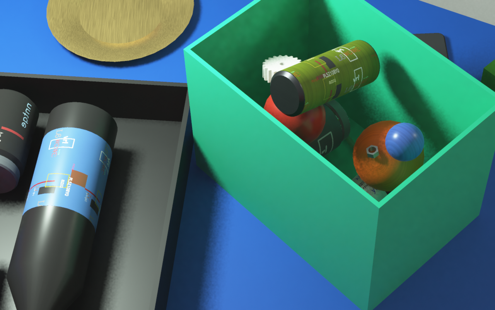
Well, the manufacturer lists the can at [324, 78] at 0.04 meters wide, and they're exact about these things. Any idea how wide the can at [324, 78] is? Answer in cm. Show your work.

True span ≈ 4.0 cm, as given
So the width is 4.0 cm.
